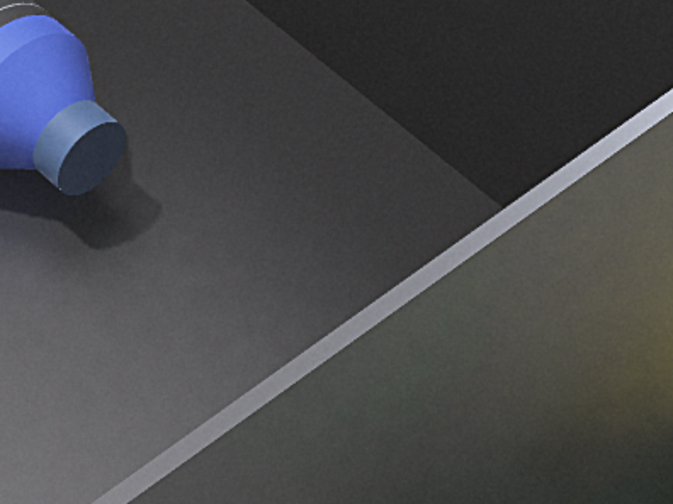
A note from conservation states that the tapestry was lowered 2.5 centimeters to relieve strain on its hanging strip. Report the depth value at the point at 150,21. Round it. About 104 centimeters.
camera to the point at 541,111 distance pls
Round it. About 94 centimeters.
